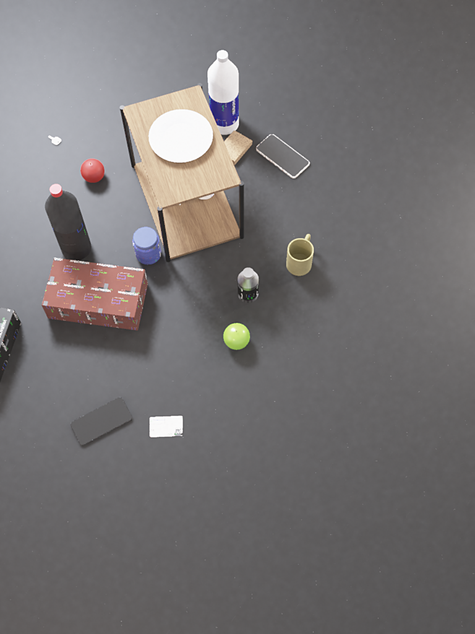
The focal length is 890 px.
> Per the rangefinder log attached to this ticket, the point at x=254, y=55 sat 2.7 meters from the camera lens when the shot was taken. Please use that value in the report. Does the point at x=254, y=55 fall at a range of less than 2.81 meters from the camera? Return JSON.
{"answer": true}
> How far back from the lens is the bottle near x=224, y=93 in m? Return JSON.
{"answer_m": 2.41}
